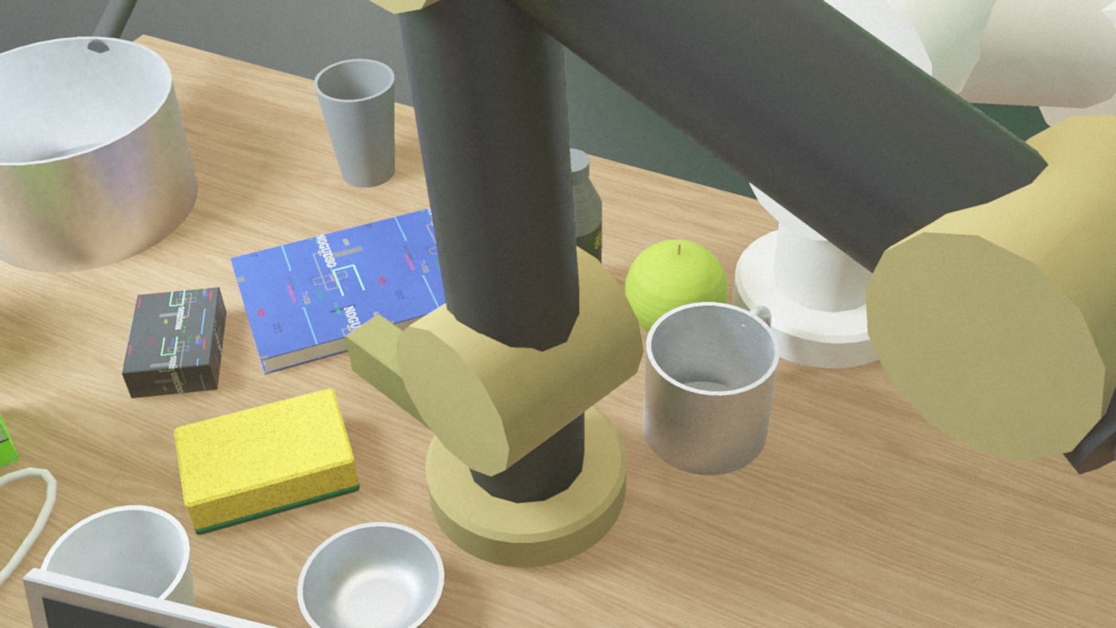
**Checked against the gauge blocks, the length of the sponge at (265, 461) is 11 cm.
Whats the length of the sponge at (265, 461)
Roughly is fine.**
11 cm.

